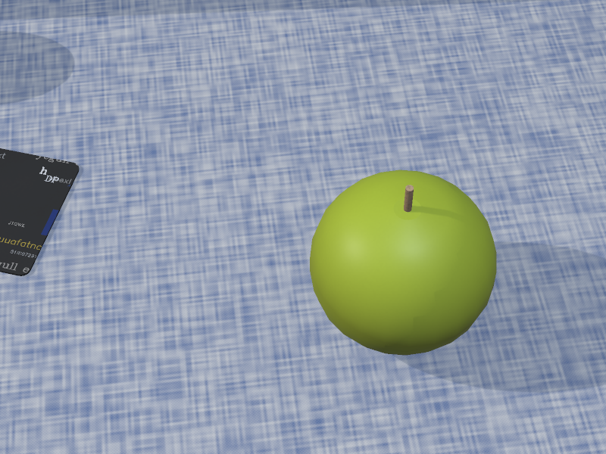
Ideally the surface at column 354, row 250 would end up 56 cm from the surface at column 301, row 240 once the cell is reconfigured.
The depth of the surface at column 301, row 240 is 44 cm.
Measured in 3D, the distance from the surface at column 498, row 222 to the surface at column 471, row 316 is 7 cm.
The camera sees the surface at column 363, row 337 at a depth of 38 cm.
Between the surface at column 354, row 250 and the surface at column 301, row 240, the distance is 7 cm.
